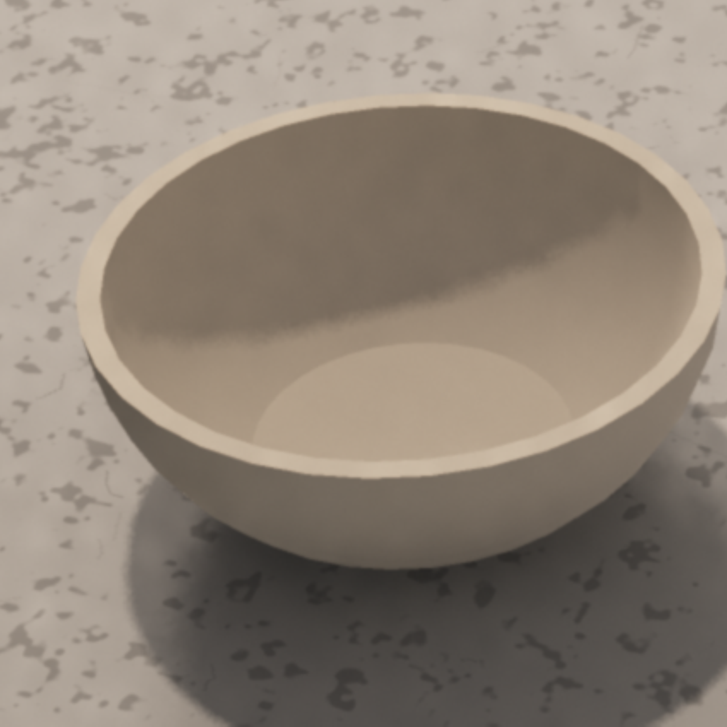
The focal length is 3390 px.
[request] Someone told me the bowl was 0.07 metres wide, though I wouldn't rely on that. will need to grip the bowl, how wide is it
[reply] 0.079 metres.
